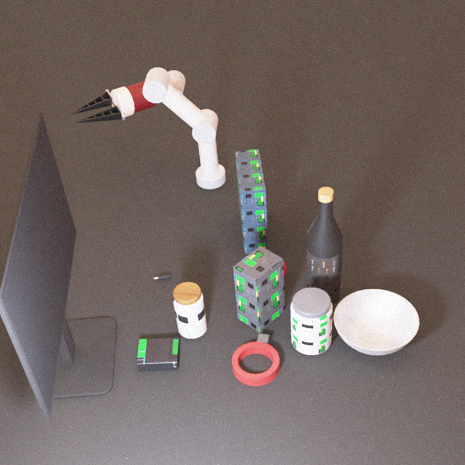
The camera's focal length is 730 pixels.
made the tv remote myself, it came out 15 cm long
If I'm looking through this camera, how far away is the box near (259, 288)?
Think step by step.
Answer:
Real span ≈ 18.8 cm
Opposite edges: (257, 248), (260, 331)
Span in pixels = √((260 - 257)² + (331 - 248)²) = 83 px
Distance from the camera = focal length · real span / span in pixels = 730 · 18.8 / 83 = 165.3 cm
